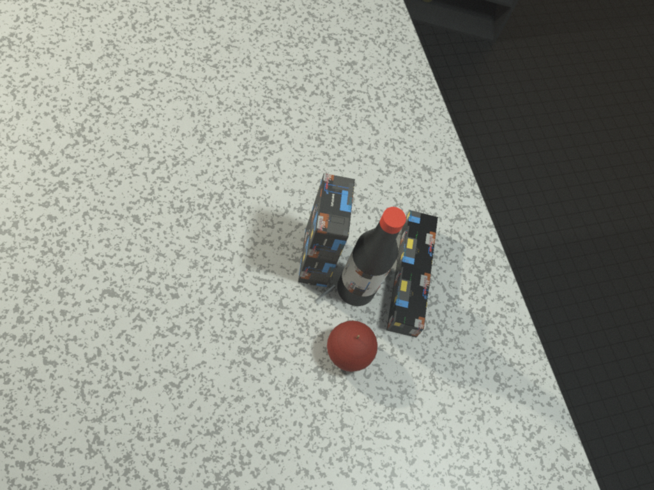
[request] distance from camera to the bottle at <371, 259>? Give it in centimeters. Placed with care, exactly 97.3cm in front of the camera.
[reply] 97.3cm from the camera.
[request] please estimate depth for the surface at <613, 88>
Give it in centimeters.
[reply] 258.6cm from the camera.
